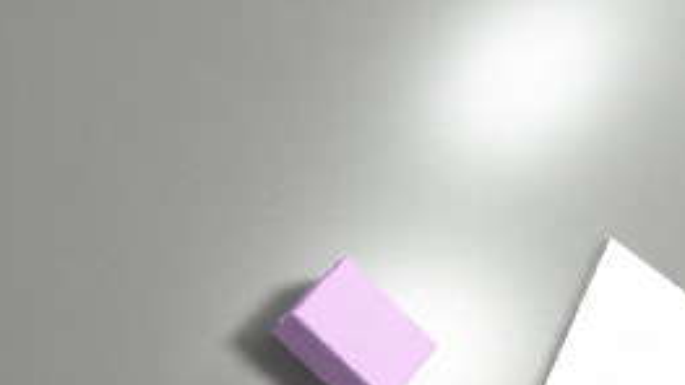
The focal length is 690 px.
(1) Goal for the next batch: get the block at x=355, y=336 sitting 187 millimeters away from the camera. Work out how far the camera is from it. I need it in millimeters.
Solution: 214
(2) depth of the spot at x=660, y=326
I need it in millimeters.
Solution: 289
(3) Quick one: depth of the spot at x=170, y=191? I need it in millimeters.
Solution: 247
